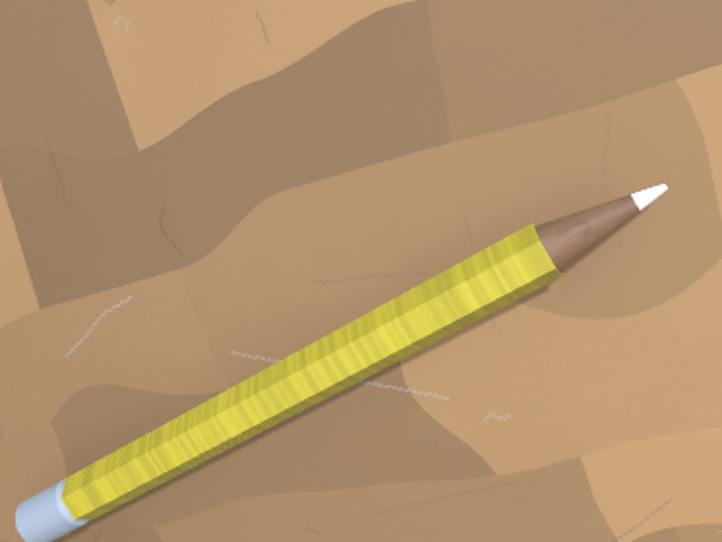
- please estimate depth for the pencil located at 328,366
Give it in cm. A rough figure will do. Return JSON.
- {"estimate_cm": 12}
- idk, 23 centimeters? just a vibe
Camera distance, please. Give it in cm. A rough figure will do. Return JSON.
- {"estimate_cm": 12}
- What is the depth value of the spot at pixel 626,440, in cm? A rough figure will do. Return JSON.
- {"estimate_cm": 13}
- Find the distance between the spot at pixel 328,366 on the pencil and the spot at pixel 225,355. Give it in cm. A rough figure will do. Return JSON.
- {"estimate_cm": 2}
